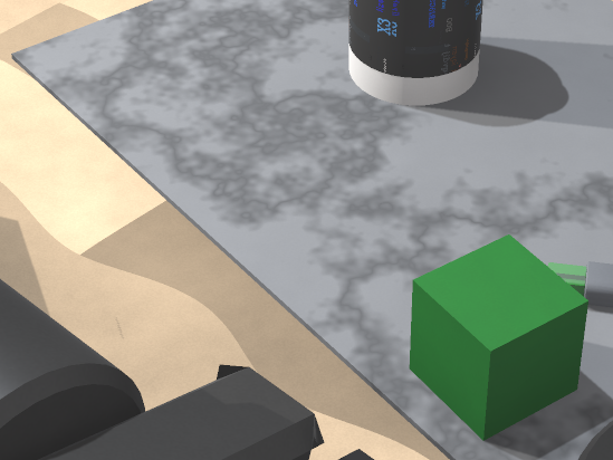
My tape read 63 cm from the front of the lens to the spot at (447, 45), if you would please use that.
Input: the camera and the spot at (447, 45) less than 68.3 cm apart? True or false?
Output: true
